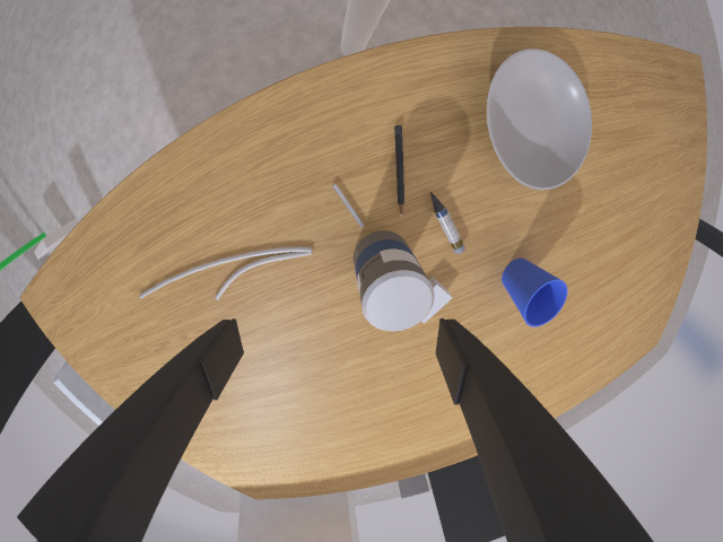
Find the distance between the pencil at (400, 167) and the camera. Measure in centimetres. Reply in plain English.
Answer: The camera is 30.8 centimetres from the pencil at (400, 167).
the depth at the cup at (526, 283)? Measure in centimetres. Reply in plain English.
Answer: Depth: 34.3 centimetres.
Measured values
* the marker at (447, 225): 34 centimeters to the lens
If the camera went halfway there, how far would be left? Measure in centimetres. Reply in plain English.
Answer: It works out to 17 centimetres.
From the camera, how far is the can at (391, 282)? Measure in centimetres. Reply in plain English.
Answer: The depth is 26 centimetres.
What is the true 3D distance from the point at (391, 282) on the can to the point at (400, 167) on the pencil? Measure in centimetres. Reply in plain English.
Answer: I get 13.8 centimetres.
